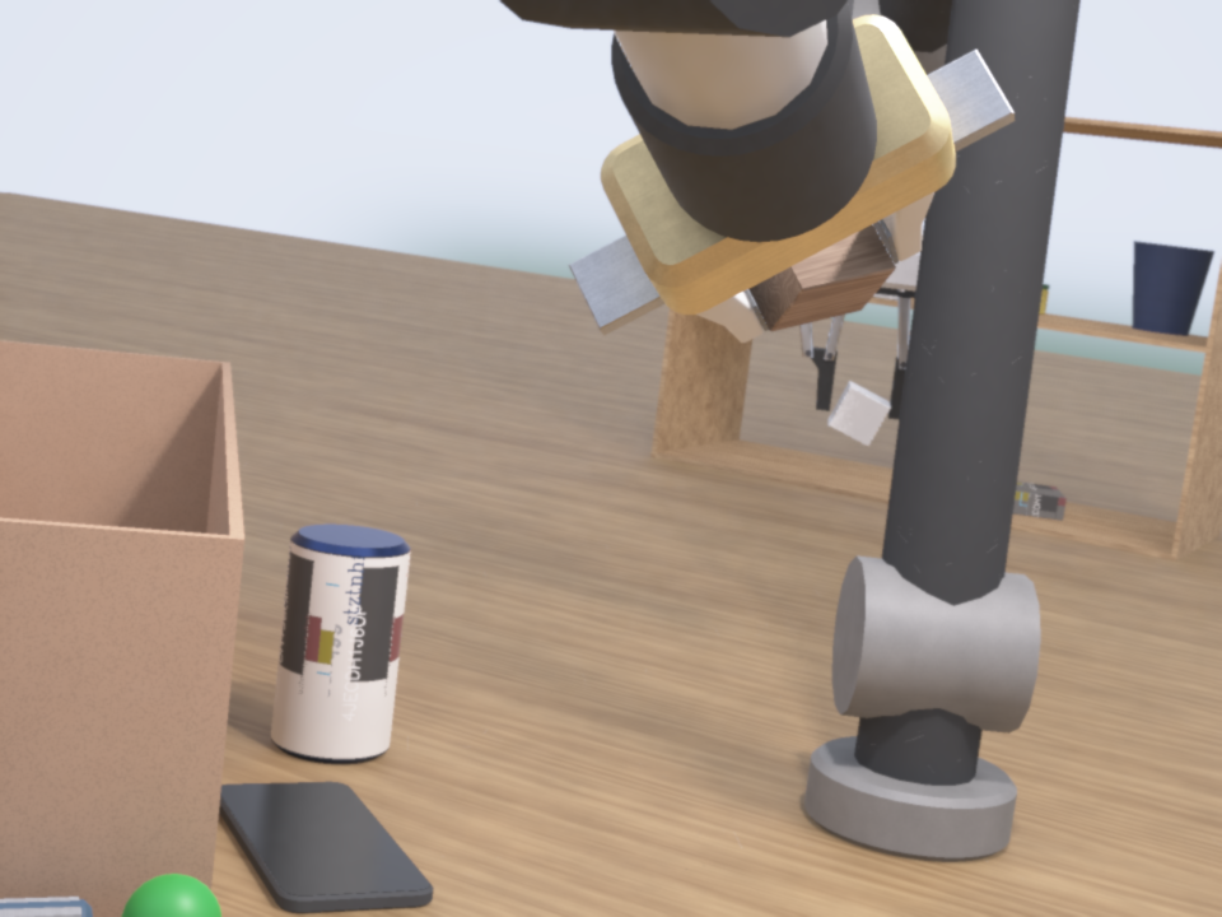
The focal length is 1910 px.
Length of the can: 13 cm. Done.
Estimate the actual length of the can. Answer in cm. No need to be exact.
13 cm end to end.
